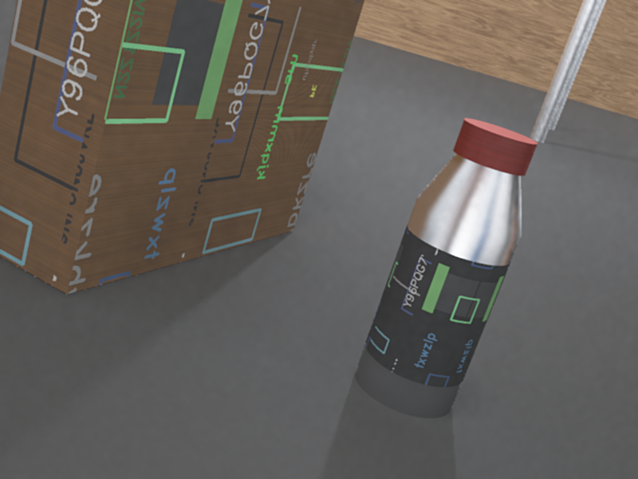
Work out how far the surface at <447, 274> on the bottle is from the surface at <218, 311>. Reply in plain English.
Estimated: 4.4 inches.
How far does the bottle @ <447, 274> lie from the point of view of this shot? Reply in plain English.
The bottle @ <447, 274> sits about 12 inches away.
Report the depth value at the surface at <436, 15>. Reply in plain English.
That's 136.1 inches.
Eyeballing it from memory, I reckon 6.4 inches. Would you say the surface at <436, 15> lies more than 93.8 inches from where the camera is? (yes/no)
yes
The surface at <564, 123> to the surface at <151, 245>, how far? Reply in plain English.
About 78.7 inches.
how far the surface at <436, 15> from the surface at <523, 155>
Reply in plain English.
~131 inches
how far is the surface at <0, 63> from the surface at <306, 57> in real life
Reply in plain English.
Around 16 inches, point to point.
